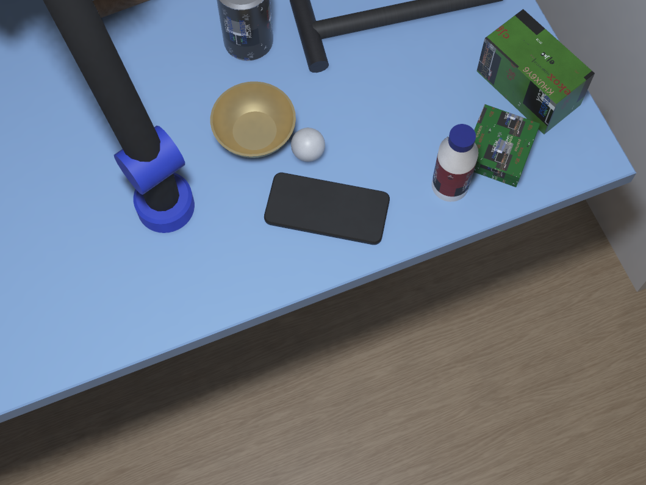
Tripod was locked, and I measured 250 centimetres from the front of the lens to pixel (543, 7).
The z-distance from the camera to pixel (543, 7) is 250 centimetres.
